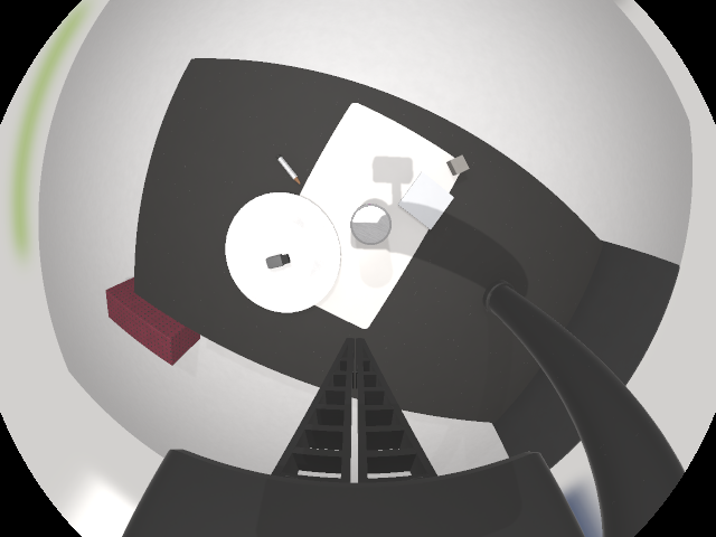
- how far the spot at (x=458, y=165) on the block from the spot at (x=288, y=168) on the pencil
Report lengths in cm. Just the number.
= 34.9
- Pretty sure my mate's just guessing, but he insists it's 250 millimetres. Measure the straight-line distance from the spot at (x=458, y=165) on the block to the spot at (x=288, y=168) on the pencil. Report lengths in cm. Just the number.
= 34.9
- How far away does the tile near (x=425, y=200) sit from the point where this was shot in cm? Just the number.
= 46.8
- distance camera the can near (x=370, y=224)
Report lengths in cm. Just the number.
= 37
